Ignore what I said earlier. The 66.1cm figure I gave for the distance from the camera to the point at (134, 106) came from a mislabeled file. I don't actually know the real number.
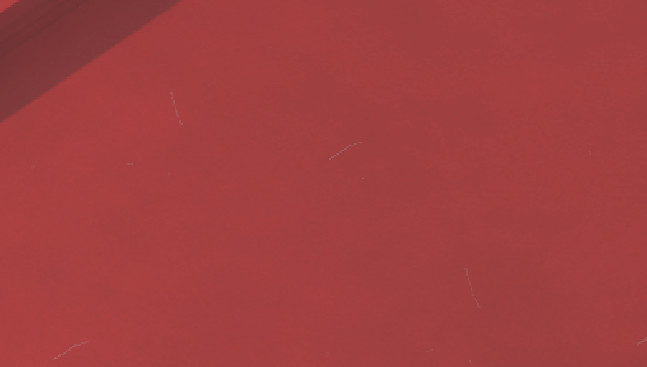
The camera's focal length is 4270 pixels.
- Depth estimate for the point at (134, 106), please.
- 83.6cm.
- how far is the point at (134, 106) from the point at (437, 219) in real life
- 6.7cm.
